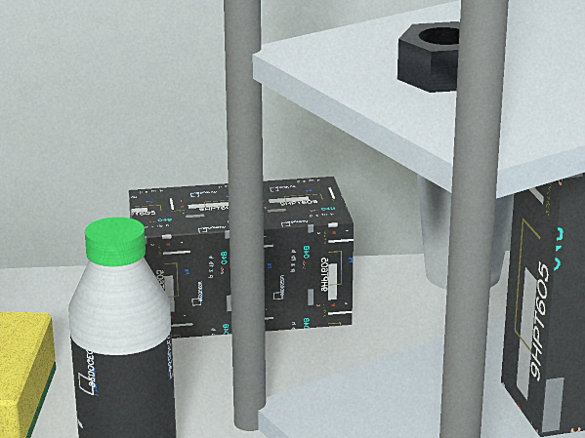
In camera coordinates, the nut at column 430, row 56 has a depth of 728 millimetres.
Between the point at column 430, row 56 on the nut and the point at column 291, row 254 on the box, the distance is 258 millimetres.
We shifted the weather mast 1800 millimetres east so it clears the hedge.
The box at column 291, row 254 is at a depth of 960 millimetres.
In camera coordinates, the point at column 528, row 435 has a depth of 854 millimetres.
